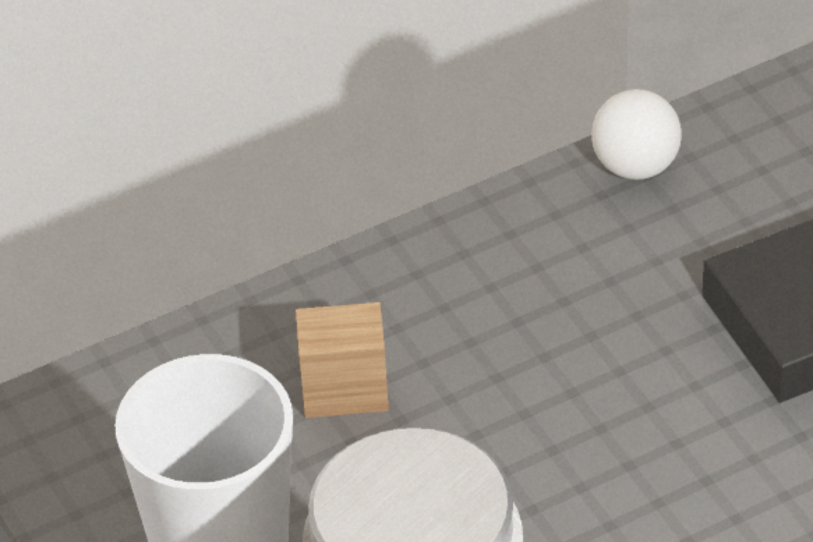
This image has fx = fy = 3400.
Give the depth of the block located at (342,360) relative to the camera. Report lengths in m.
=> 1.41 m.
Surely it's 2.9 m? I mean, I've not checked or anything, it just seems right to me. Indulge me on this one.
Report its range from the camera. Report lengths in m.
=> 1.41 m.
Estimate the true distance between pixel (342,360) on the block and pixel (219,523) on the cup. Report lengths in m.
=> 0.15 m.
